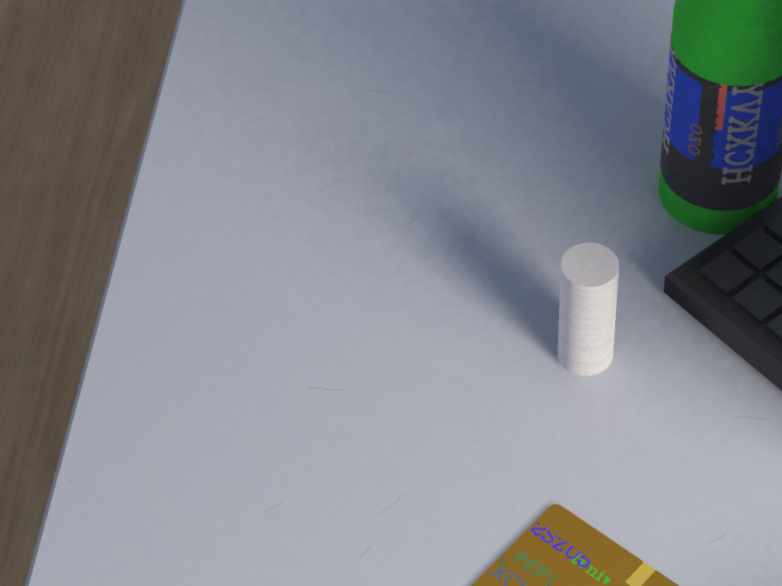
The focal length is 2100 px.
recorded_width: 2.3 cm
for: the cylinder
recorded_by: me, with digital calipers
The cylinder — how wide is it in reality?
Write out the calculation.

Actual size = 2.3 cm (given)
There's nothing to calculate: the width is 2.3 cm.
